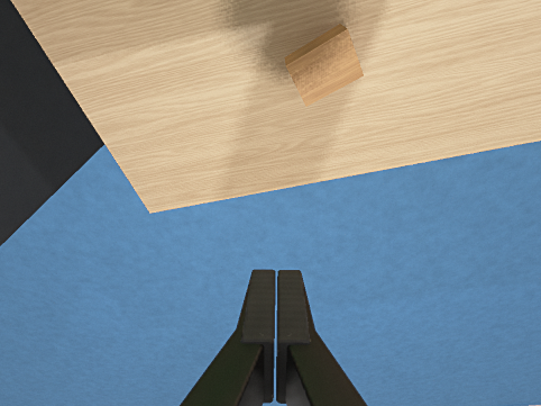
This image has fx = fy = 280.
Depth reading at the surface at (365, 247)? Around 159.4 cm.
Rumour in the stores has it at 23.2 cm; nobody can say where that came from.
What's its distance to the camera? Around 159.4 cm.
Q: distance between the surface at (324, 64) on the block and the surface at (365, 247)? Around 145 cm.
